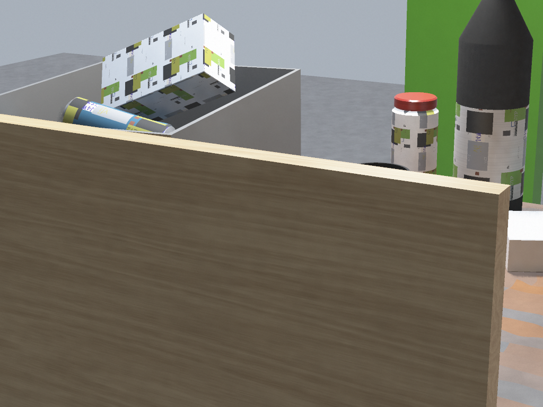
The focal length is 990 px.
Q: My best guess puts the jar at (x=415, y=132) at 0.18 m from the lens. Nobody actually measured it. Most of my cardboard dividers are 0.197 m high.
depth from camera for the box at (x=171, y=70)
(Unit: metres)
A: 1.238 m
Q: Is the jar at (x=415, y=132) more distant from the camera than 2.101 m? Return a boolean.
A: false
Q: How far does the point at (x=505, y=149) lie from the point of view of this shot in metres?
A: 1.194 m
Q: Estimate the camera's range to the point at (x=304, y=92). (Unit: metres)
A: 5.84 m
